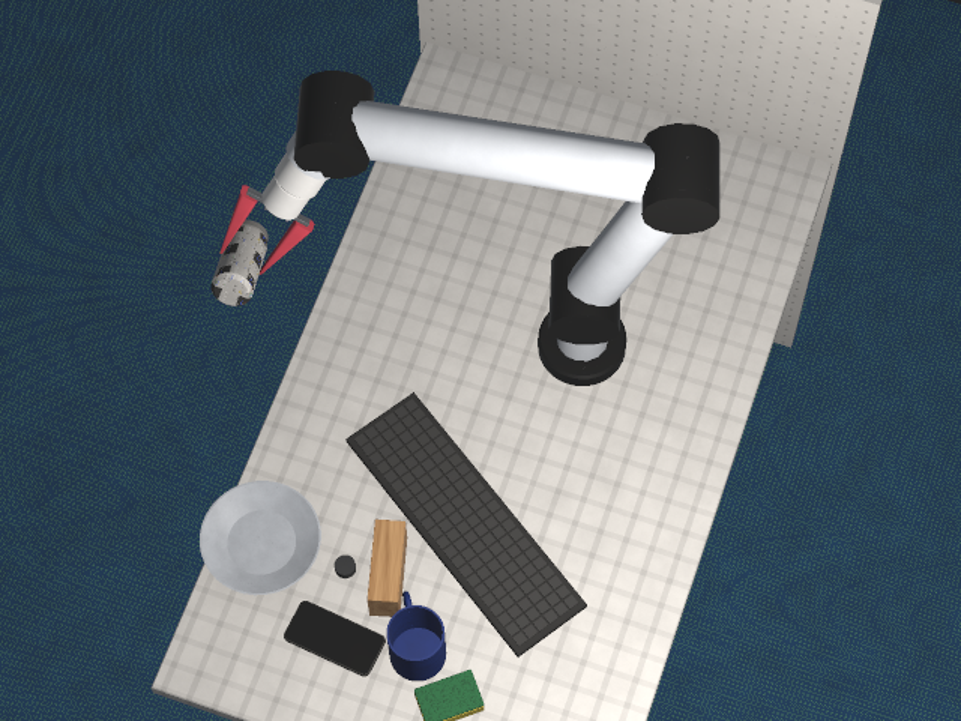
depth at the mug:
11 feet
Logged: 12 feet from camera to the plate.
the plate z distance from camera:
12 feet
